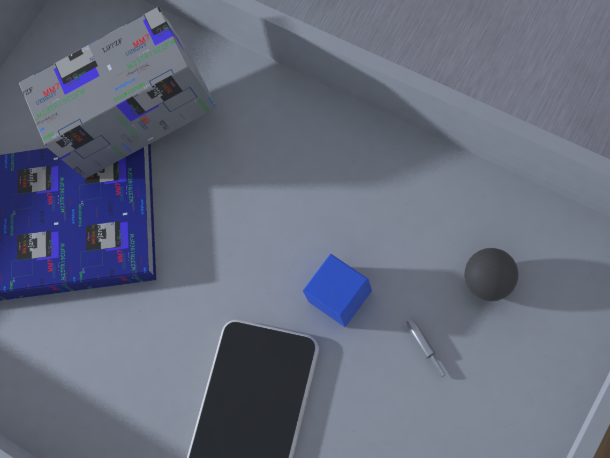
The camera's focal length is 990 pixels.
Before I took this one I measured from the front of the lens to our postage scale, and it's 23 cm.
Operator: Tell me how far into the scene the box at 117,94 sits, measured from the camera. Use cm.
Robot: 74 cm.
